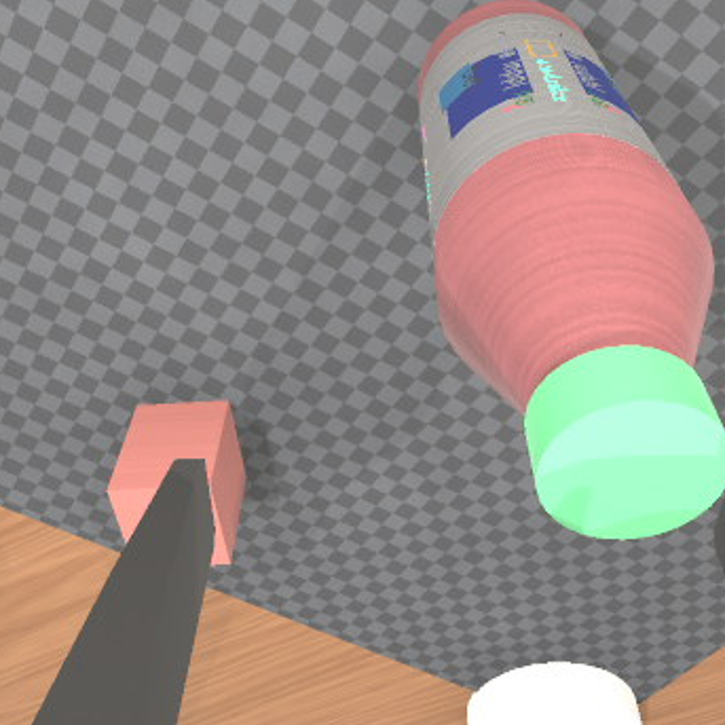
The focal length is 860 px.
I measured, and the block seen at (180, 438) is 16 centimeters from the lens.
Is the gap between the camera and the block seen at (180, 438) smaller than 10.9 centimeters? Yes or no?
no
